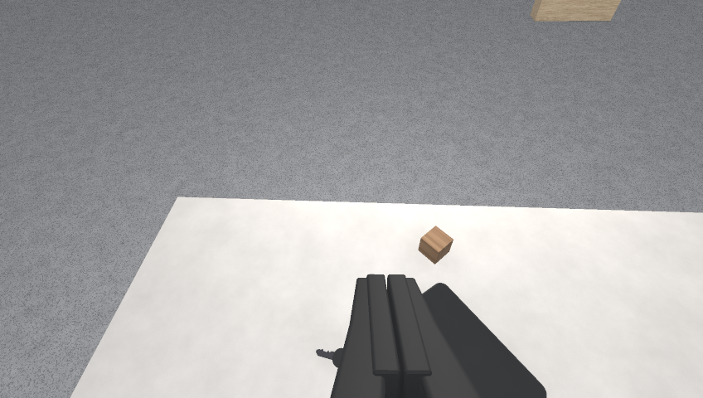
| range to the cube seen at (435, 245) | 43.4 centimetres |
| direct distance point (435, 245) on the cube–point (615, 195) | 155.9 centimetres |
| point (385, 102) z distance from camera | 207.9 centimetres |
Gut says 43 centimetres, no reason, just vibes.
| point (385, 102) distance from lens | 207.9 centimetres |
